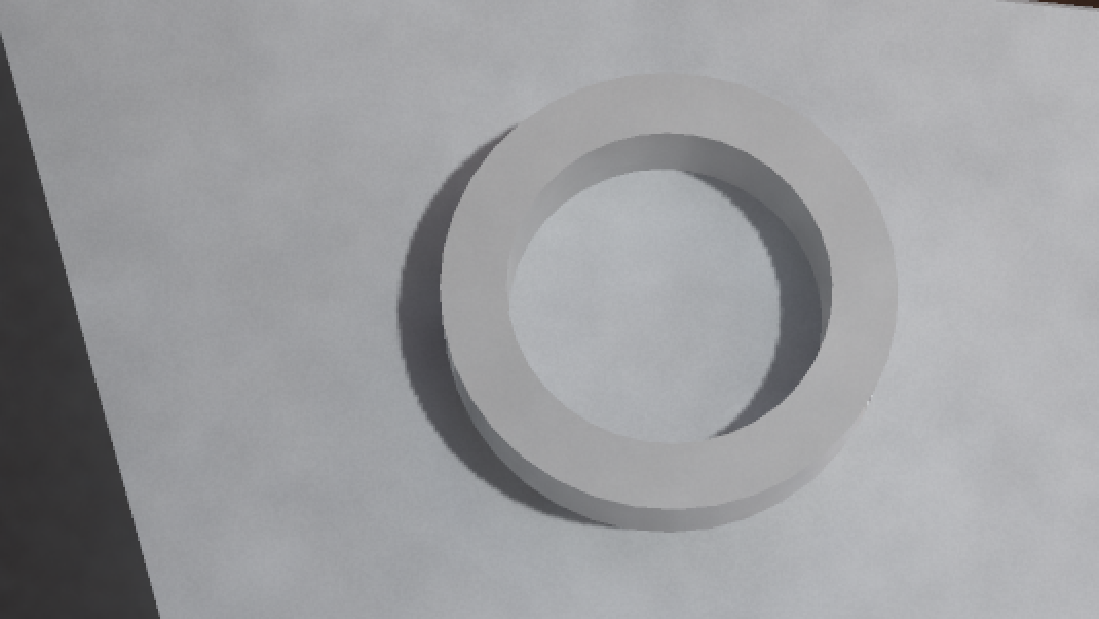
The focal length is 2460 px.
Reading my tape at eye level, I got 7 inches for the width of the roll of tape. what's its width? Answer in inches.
7 inches.

